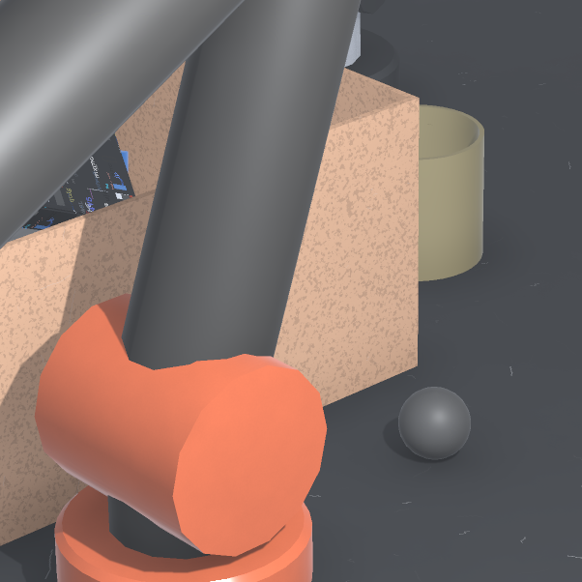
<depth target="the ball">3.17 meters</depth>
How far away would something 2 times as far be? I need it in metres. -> 6.34 meters
